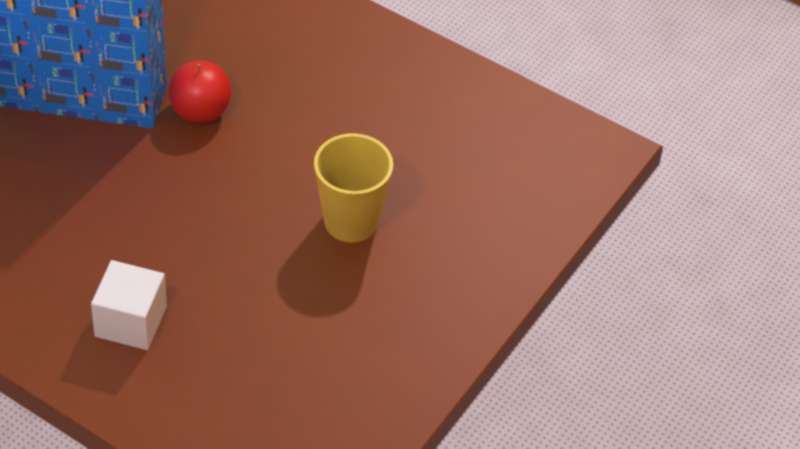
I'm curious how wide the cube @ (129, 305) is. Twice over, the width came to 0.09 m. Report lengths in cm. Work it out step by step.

Actual size ≈ 9.0 cm (given)
So the width is 9.0 cm.
